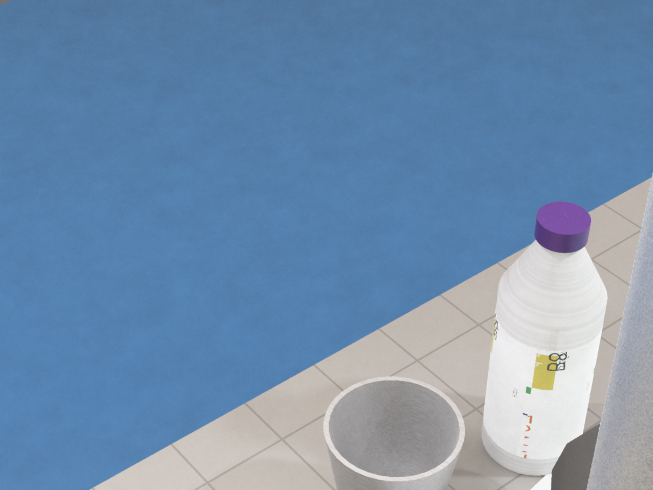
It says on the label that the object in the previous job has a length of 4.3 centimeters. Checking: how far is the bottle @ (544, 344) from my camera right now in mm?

~753 millimetres

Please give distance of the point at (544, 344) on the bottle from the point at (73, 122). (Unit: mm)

~1599 millimetres

